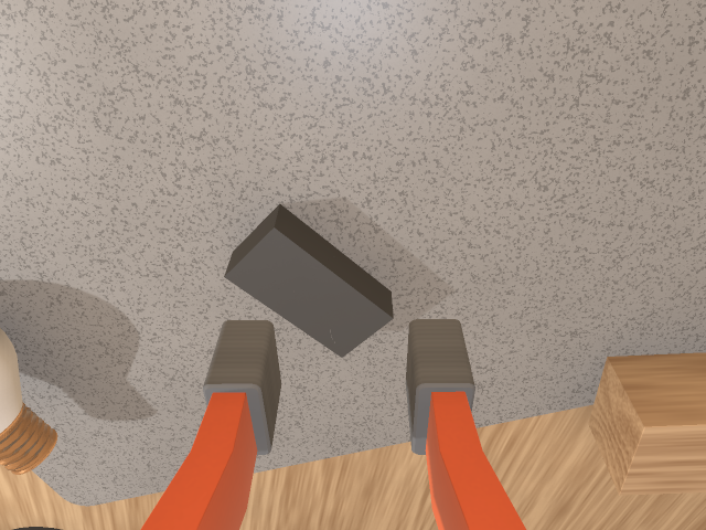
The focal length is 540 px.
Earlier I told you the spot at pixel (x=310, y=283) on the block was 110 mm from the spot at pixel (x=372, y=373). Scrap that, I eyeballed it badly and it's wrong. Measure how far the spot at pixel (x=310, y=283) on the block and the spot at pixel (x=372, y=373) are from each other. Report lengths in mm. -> about 79 mm
